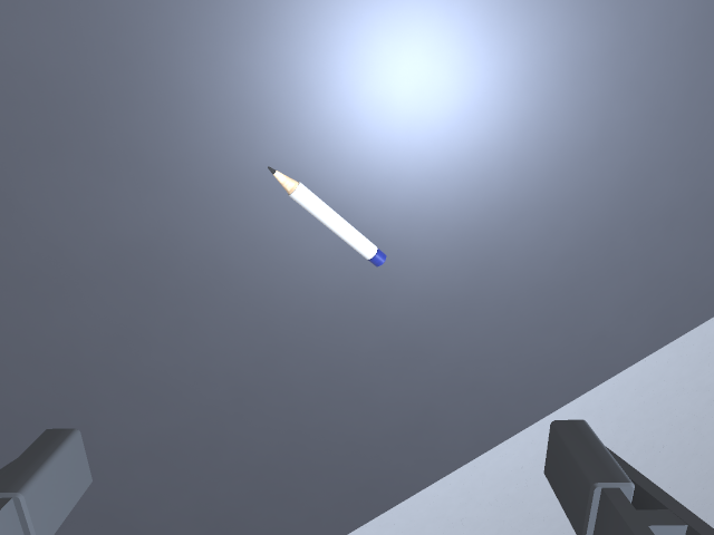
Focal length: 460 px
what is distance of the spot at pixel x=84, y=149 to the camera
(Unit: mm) Approx. 260 mm
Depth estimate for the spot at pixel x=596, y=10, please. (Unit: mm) Approx. 304 mm
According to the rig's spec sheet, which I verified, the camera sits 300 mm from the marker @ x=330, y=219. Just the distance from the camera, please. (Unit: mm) 300 mm
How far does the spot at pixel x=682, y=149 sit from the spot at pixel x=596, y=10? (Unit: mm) Approx. 143 mm
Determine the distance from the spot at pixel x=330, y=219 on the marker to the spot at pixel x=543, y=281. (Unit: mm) Approx. 200 mm
